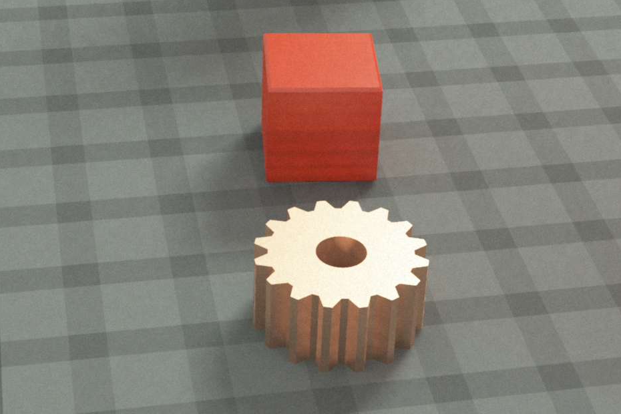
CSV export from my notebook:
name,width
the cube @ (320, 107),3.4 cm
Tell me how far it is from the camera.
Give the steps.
True size ≈ 3.4 cm (from the question)
Edge pixels: (262, 107), (381, 107)
Apparent size = 381 - 262 = 119 px
Focal length ≈ 1570 px
Distance from the camera = focal length · true size / apparent size = 1570 · 3.4 / 119 = 44.9 cm
